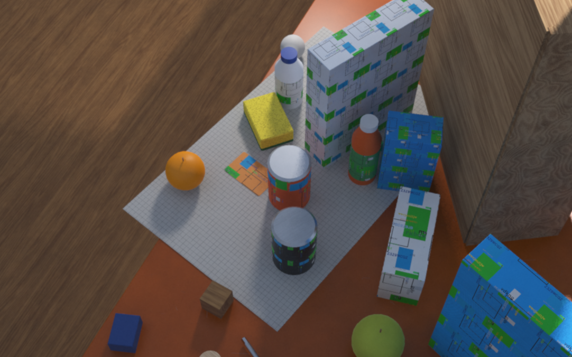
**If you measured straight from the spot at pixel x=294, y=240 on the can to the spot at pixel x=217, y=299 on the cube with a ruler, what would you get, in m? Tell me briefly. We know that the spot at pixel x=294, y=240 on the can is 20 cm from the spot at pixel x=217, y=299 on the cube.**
According to the information above, 0.2 metres.

